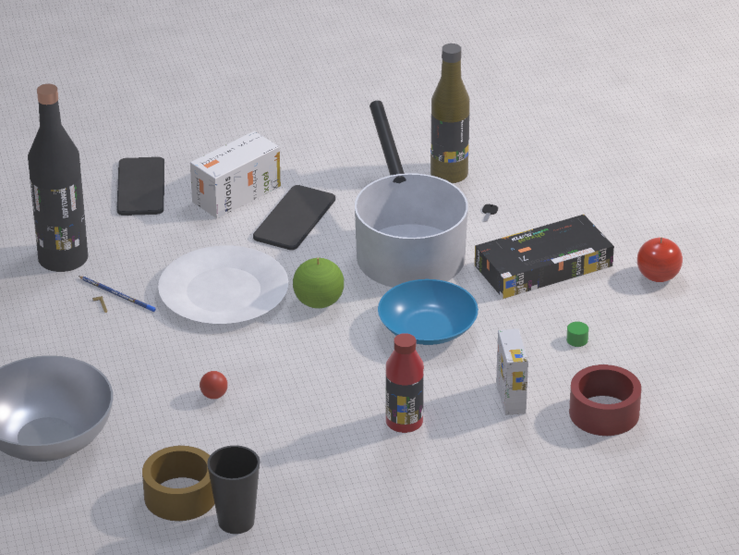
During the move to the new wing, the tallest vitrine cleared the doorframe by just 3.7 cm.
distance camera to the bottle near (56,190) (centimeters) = 369
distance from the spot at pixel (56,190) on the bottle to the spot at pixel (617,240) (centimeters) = 86
